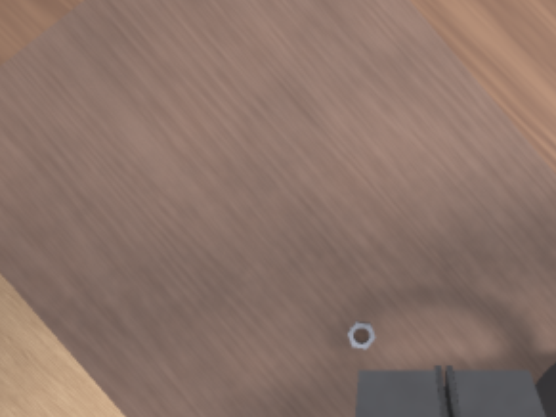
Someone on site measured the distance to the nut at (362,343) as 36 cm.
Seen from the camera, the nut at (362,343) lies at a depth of 36 cm.
